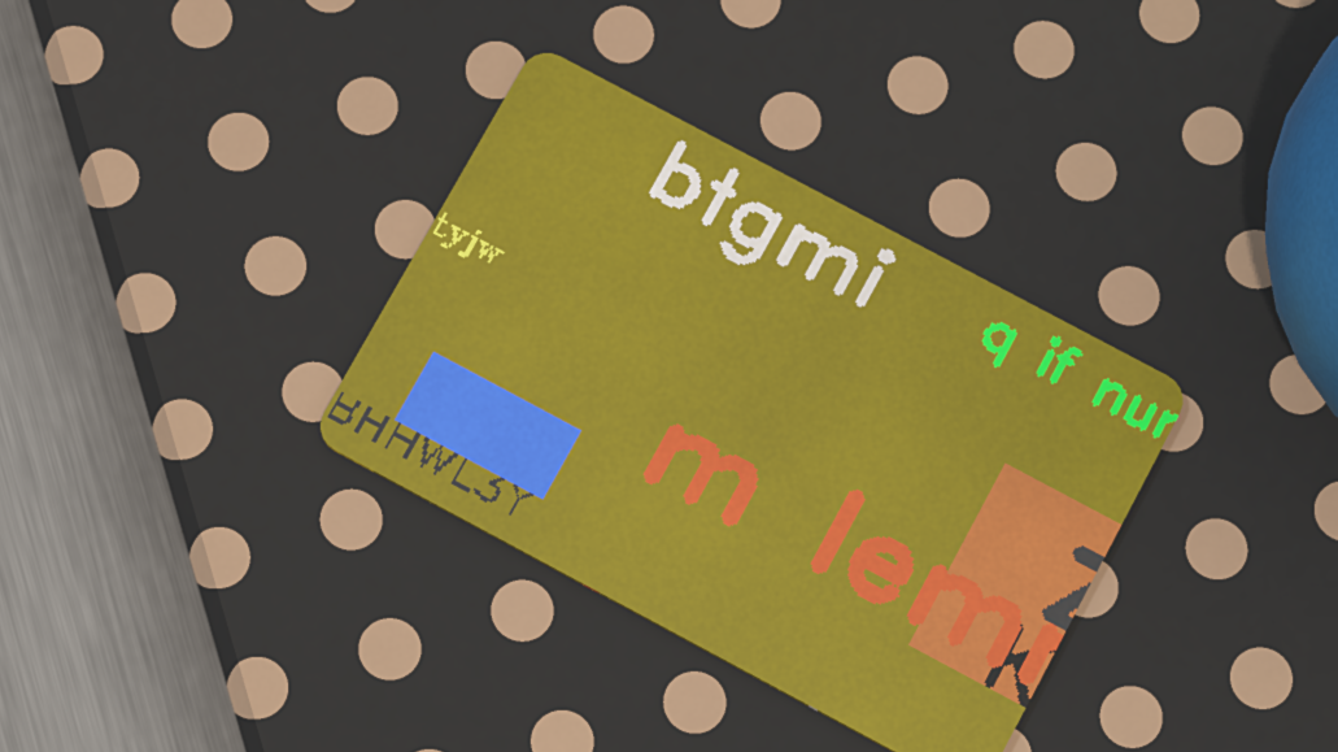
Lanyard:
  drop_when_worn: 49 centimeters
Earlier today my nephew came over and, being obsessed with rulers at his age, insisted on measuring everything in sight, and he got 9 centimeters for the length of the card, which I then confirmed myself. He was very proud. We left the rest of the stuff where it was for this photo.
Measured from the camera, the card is 45 centimeters away.
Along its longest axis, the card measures 9 centimeters.
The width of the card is 6 centimeters.
